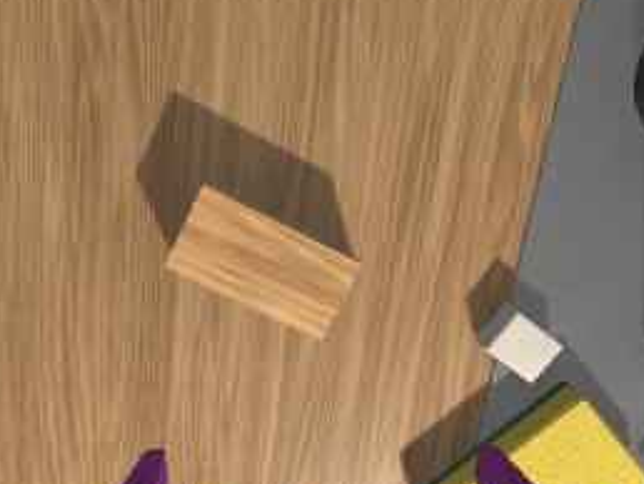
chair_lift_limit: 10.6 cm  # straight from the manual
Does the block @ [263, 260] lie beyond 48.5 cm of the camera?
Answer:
no
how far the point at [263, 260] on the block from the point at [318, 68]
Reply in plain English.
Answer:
Just about 9.7 cm.
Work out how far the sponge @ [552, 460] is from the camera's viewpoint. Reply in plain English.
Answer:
Roughly 34.8 cm.
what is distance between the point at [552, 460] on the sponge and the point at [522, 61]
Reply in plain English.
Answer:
I'd say 20.7 cm.
